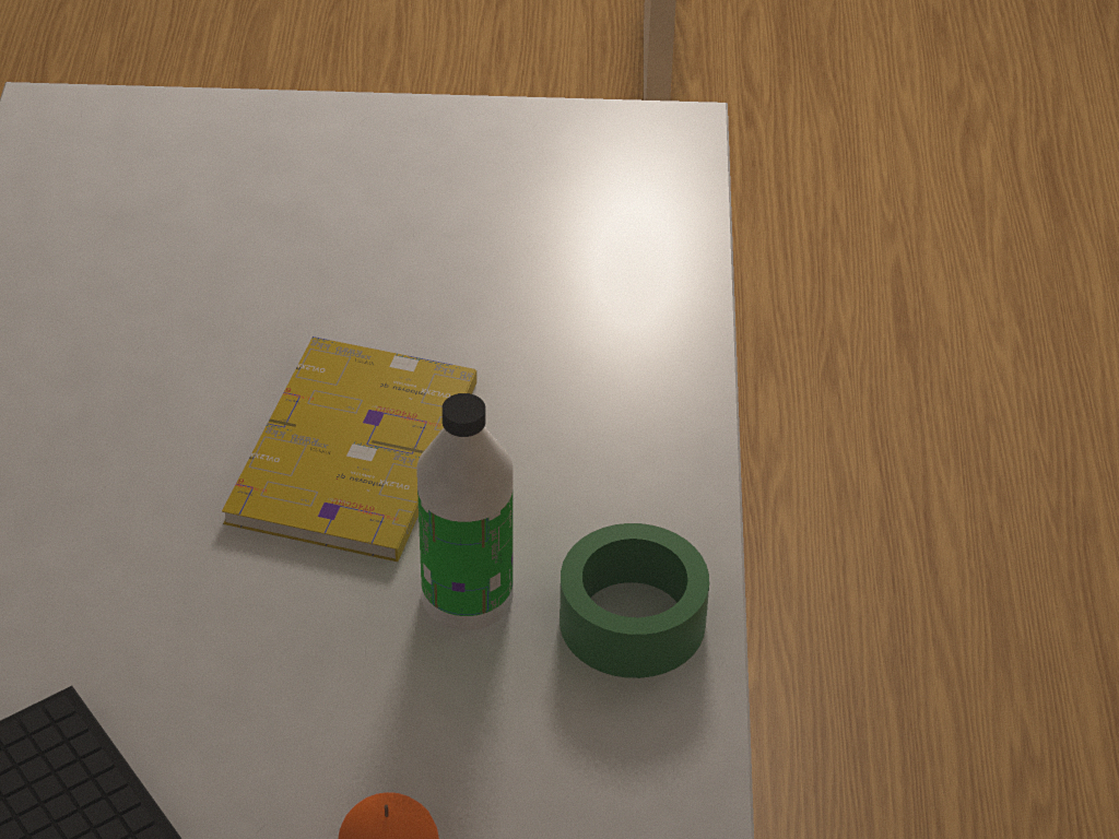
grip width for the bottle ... 0.07 metres.
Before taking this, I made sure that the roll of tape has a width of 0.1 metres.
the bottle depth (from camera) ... 1.58 metres.
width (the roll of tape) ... 0.1 metres.
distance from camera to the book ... 1.76 metres.
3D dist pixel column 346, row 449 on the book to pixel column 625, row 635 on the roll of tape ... 0.29 metres.
